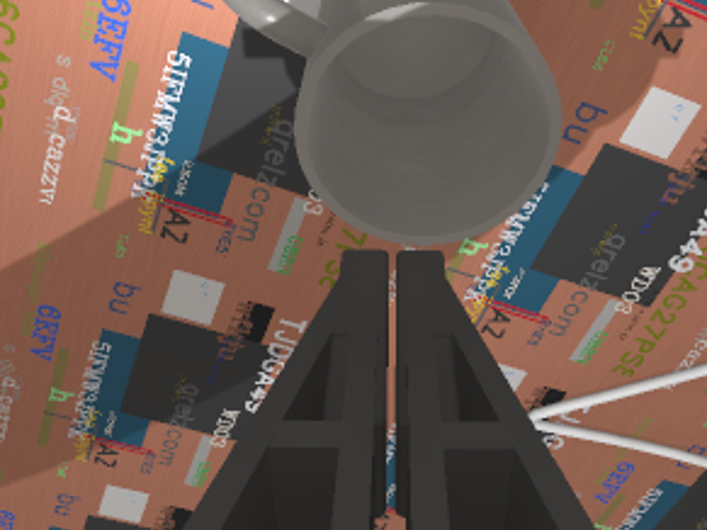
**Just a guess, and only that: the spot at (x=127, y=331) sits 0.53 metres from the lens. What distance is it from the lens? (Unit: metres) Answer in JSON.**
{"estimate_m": 0.35}

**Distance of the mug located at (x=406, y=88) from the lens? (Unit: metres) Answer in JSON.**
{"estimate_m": 0.27}

